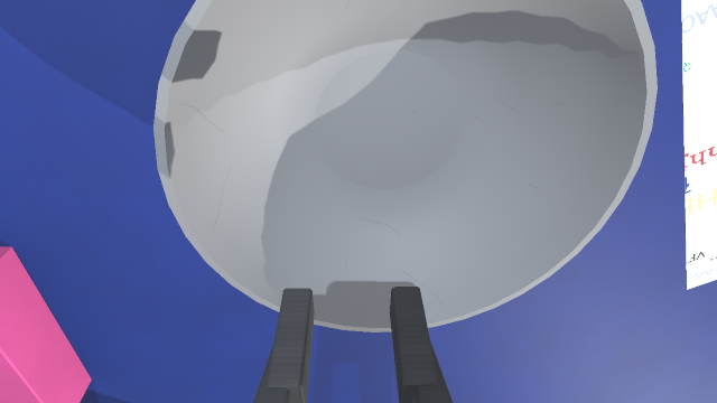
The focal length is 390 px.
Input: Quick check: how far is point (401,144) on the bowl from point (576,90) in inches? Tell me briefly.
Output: Close to 2.7 in.
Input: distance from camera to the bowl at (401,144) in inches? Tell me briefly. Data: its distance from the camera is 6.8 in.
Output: From what you told me, 6.8 in.
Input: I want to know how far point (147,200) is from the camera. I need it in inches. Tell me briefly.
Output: 7.3 in.
